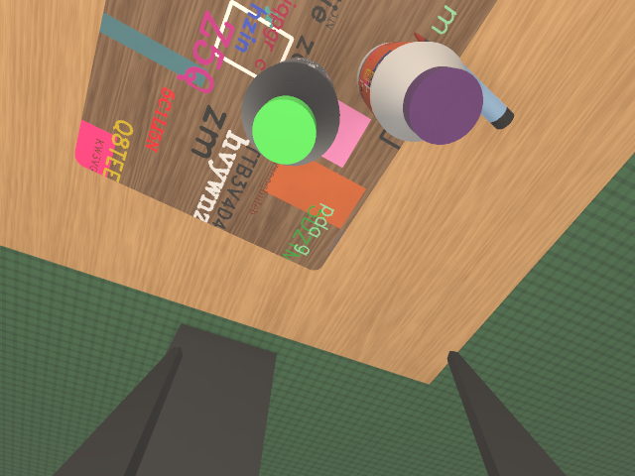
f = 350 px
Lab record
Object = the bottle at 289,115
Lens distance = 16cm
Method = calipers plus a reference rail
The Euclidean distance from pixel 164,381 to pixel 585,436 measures 235cm.
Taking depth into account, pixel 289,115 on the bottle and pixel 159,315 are 143cm apart.
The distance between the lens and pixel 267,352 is 147cm.
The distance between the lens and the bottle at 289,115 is 16cm.
